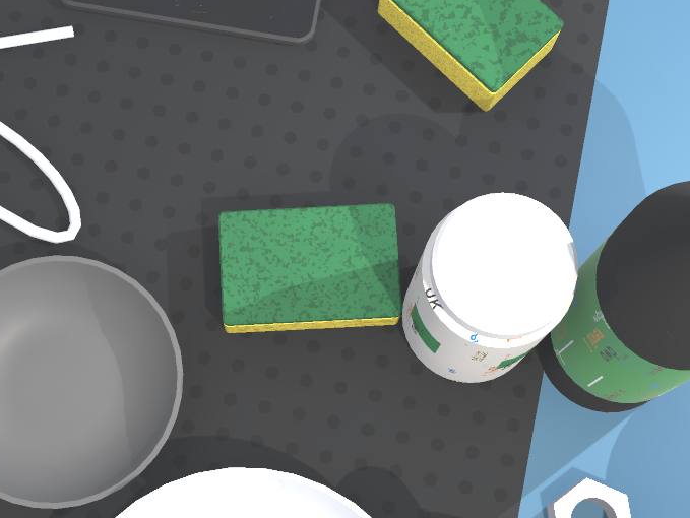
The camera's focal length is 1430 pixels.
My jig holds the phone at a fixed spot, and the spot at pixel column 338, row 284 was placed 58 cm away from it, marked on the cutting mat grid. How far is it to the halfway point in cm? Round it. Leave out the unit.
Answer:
29
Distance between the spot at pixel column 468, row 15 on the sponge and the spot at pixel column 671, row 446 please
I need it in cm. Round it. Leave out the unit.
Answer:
20
